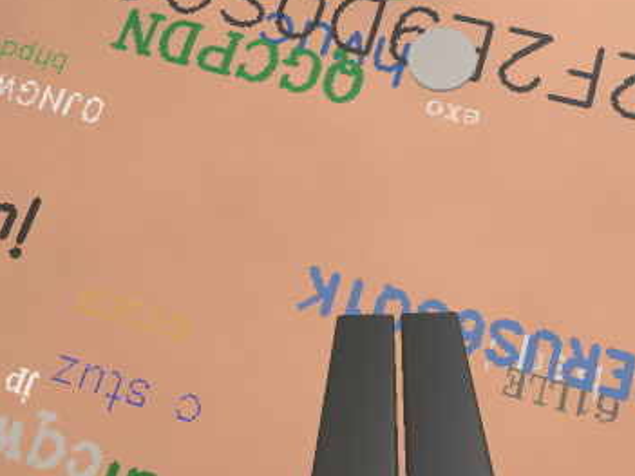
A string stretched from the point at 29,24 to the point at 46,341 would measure 11 cm.
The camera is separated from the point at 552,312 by 20 cm.
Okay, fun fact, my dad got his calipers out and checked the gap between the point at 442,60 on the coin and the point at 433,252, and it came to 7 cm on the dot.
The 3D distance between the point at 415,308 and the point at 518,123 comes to 7 cm.
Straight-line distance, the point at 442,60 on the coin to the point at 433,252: 7 cm.
